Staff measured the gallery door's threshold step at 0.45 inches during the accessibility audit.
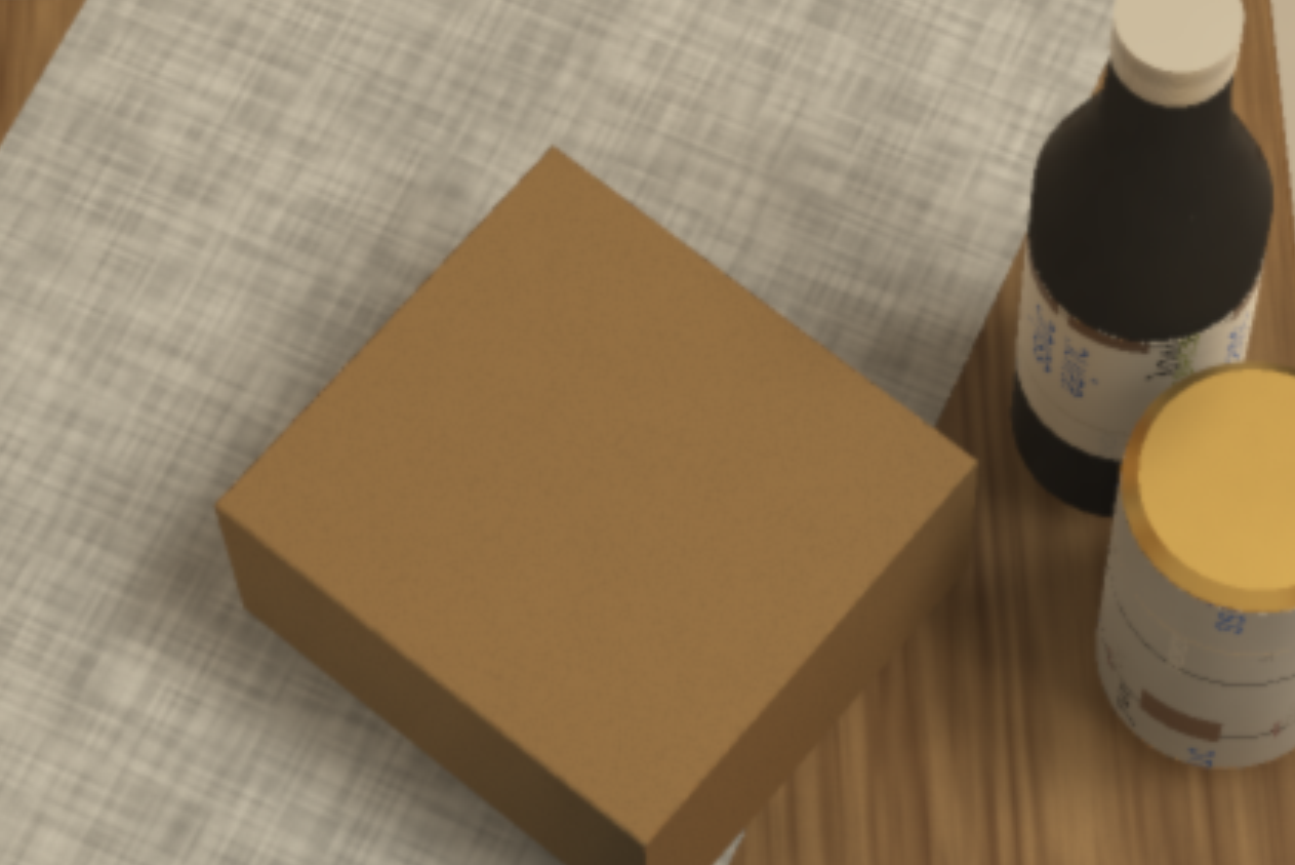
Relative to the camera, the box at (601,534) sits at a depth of 47 inches.
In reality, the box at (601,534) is 6 inches wide.
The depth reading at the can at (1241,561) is 45 inches.
